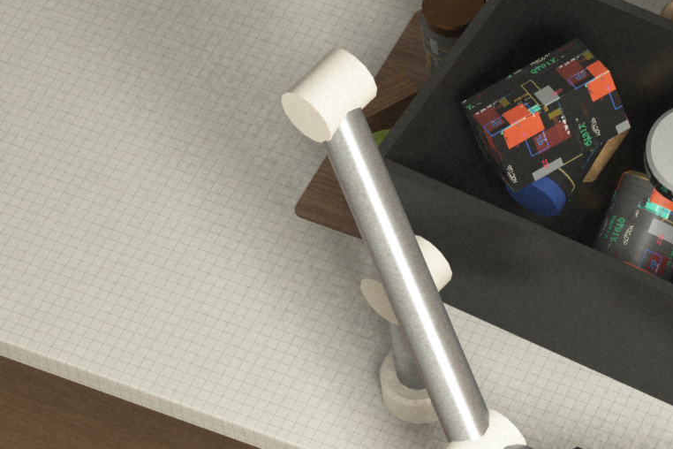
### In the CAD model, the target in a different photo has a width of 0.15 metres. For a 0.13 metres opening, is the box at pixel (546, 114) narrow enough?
Yep.

